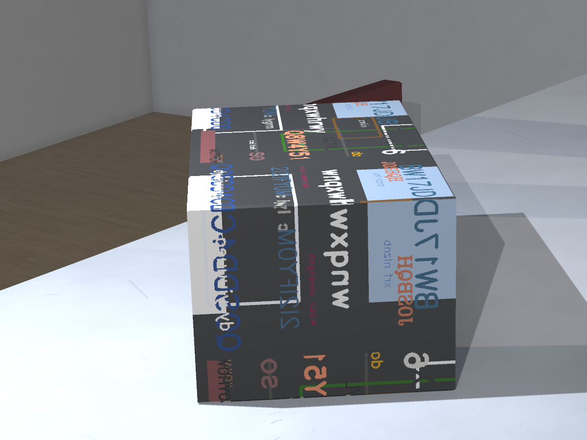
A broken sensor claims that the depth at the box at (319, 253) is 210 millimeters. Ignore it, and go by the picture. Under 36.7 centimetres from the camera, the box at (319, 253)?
No.
